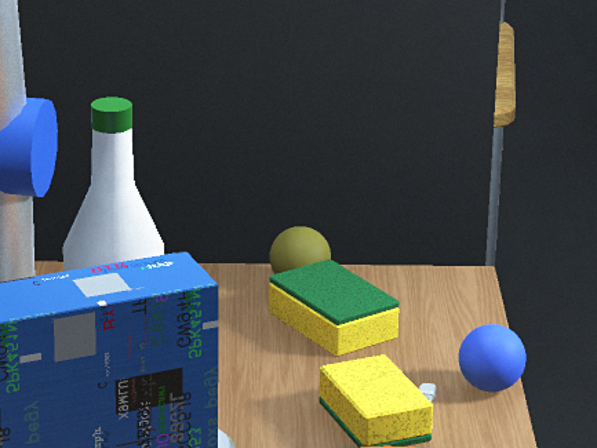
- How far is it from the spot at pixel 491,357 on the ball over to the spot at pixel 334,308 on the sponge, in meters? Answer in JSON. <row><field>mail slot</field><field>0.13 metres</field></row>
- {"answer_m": 0.16}
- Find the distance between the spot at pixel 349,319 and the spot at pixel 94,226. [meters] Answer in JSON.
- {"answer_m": 0.34}
